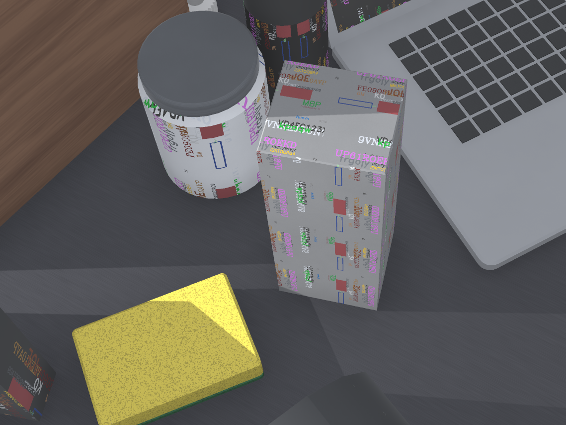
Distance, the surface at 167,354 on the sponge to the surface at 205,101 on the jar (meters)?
0.171
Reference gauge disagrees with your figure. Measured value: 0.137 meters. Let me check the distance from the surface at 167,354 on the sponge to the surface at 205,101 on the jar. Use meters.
0.137
